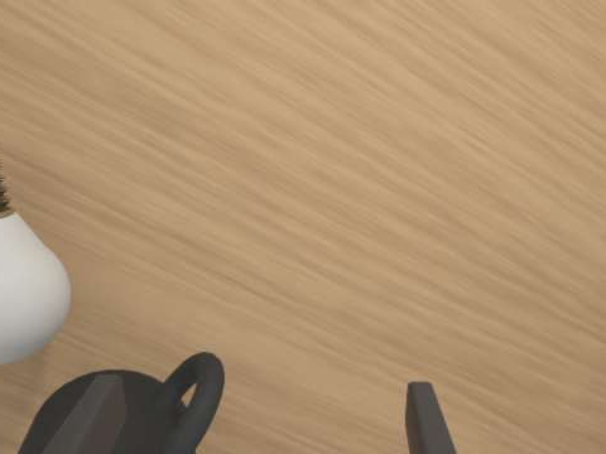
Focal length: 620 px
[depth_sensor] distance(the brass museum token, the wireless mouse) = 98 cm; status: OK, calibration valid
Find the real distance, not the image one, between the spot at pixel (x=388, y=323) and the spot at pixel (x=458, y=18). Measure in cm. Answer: 14
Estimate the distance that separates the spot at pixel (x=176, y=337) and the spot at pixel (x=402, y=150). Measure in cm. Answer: 13
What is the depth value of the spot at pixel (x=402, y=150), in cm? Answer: 28
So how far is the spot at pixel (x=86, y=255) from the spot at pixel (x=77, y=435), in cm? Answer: 15
